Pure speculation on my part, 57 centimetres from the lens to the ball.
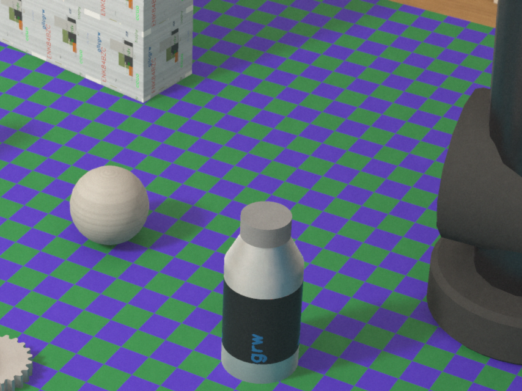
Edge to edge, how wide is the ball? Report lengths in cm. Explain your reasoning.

Distance ≈ 118.8 cm
Endpoints: (69, 205), (148, 205)
Size in the image = 148 − 69 = 79 px
Focal length ≈ 1800 px
Physical size = distance × size in the image / focal length = 118.8 × 79 / 1800 = 5.2 cm
